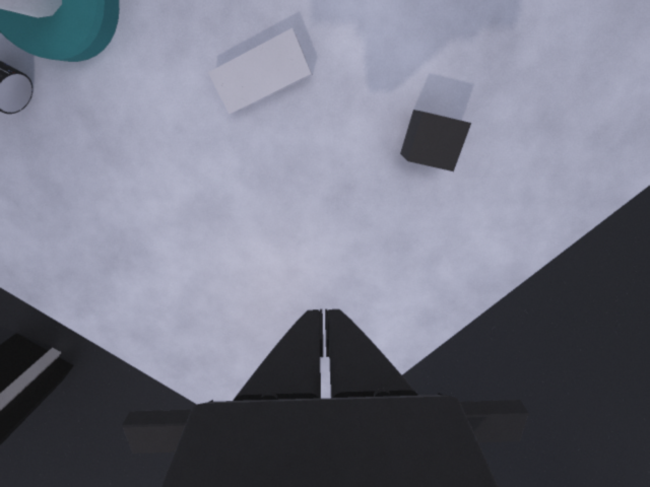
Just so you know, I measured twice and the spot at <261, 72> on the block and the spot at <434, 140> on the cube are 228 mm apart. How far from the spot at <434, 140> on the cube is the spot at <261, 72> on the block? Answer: 228 mm
